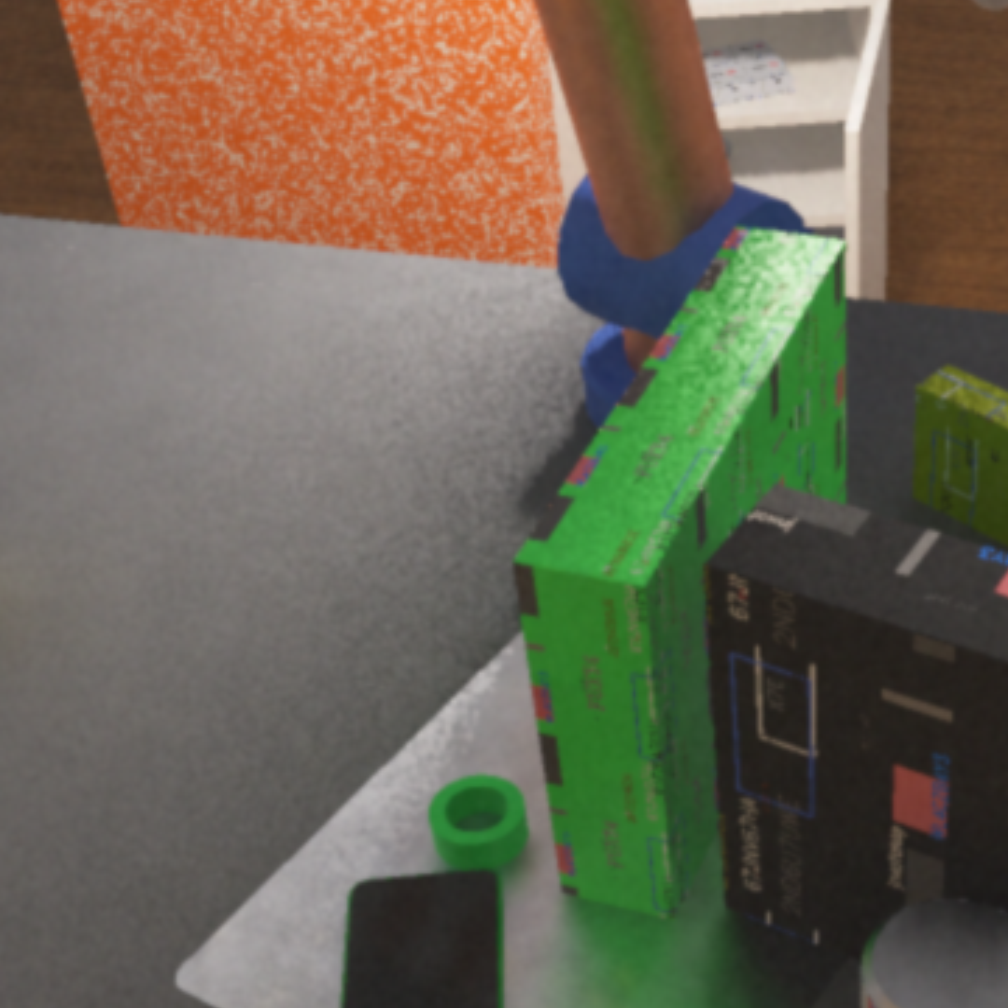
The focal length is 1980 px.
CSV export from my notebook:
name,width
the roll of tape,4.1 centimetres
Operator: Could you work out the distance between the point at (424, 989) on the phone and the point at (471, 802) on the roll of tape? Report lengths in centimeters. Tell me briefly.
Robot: Straight line: 10.9 cm.
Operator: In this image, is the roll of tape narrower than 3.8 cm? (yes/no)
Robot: no
